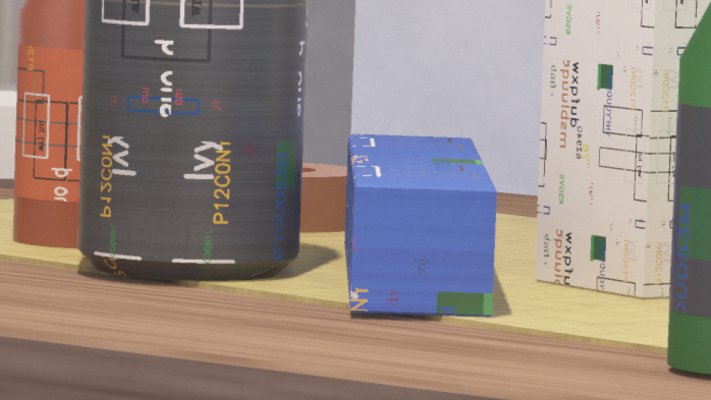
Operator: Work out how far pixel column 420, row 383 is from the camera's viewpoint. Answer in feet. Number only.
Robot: 4
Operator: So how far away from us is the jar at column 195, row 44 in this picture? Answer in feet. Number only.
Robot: 4.6
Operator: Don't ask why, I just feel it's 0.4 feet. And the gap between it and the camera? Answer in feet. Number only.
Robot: 4.6
